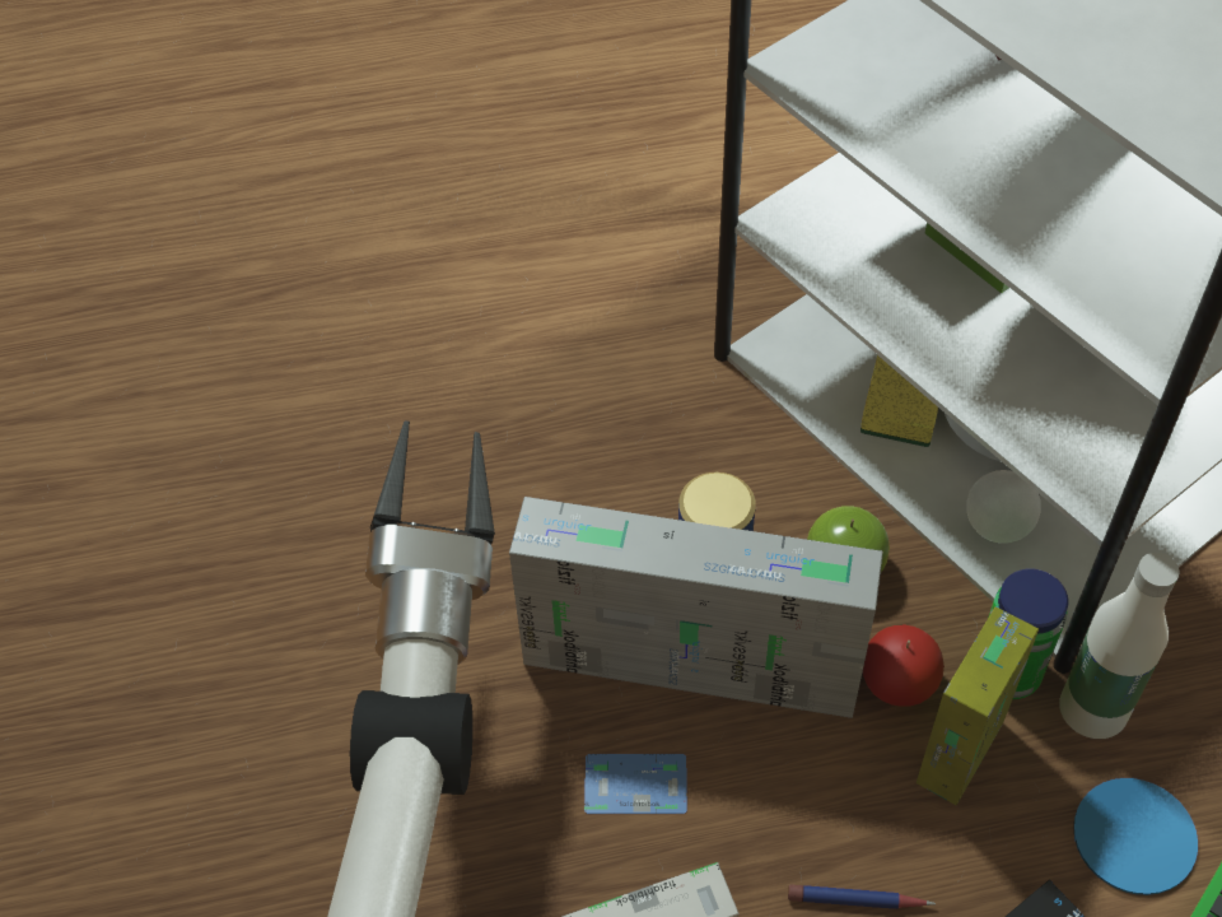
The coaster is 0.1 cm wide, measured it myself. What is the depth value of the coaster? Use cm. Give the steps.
0.1 cm can't be right, so I'll go by the picture.
Real size ≈ 9.9 cm
Edge pixels: (1090, 791), (1180, 881)
Size in pixels = √((1180 - 1090)² + (881 - 791)²) = 127 px
Focal length ≈ 1700 px
Depth = focal length × real size / size in pixels = 1700 × 9.9 / 127 = 132.5 cm
